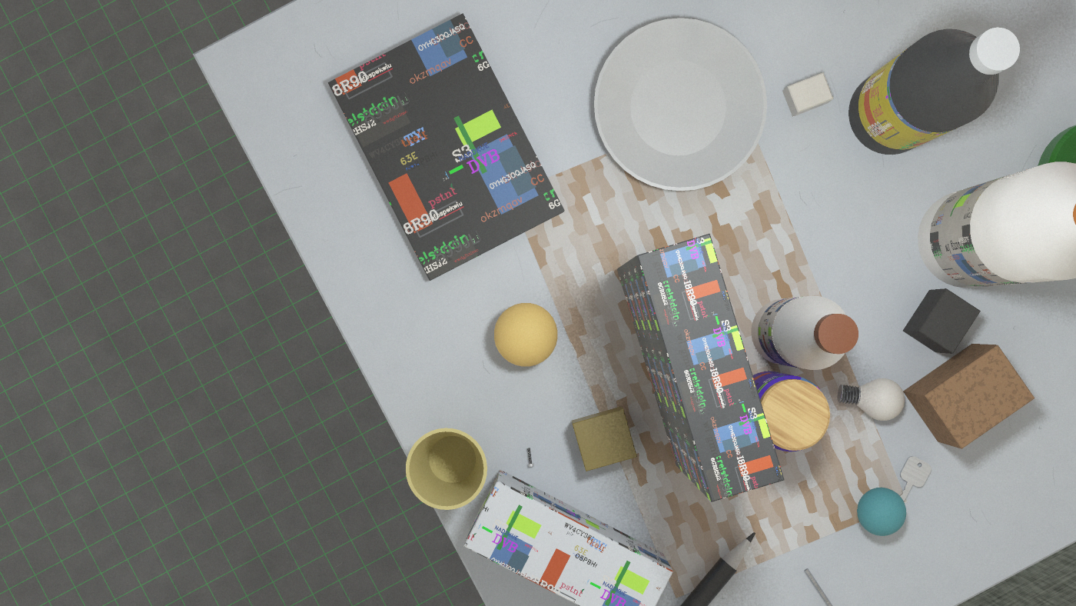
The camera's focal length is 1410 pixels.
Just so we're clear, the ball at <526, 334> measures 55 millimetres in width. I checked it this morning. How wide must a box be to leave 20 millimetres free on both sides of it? 95 millimetres
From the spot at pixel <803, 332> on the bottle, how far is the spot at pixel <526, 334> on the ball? 249 millimetres
